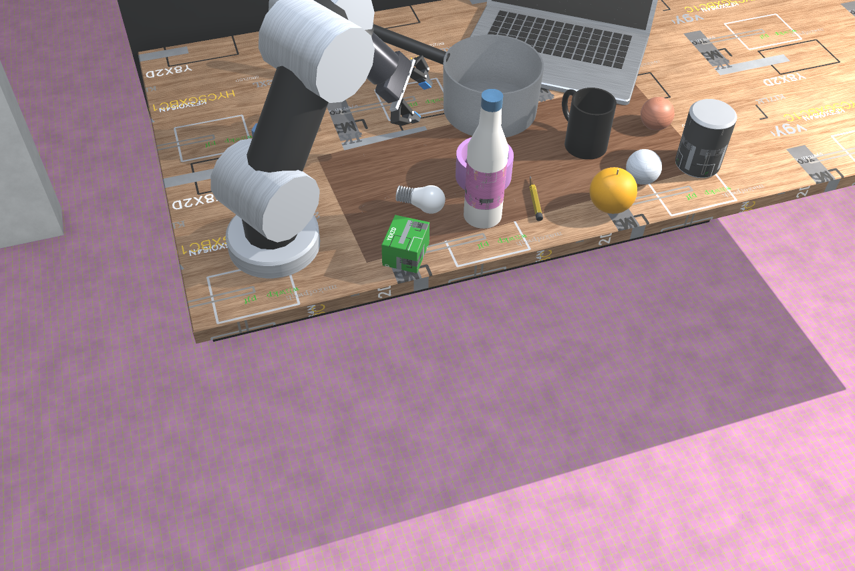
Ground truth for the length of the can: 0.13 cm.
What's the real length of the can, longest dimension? About 0.13 metres, going by the photo. Is 0.13 cm a typo?
